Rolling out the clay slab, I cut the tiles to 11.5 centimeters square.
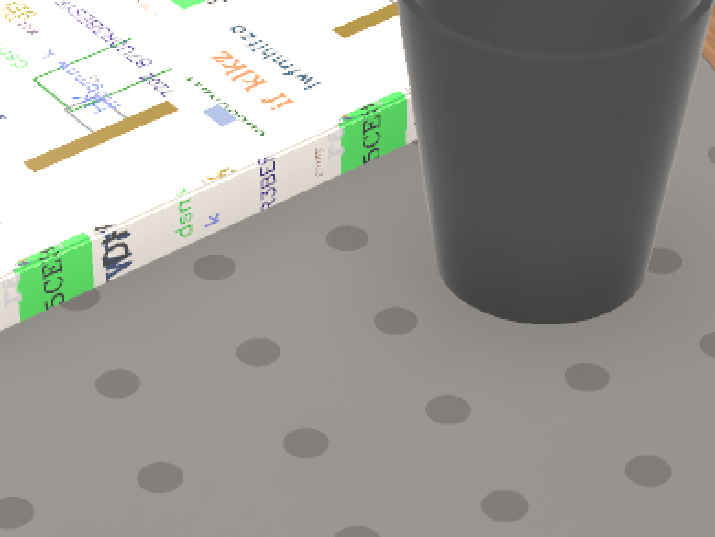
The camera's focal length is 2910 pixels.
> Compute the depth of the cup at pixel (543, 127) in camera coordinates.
About 76.2 centimeters
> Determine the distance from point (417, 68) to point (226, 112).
About 10.4 centimeters
